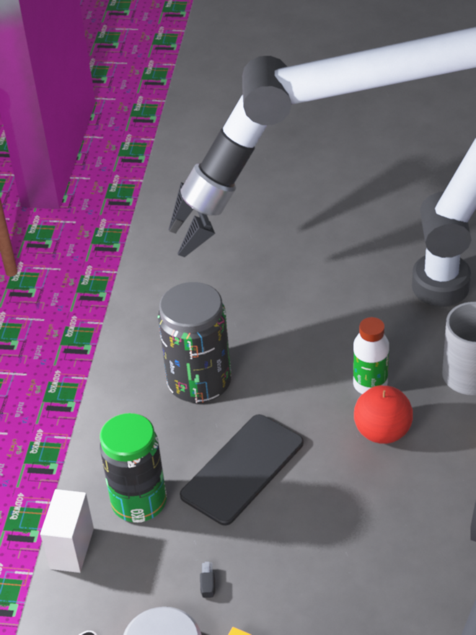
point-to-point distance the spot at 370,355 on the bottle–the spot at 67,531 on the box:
0.43 meters.
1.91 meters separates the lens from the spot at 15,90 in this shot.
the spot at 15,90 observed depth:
1.91 meters.
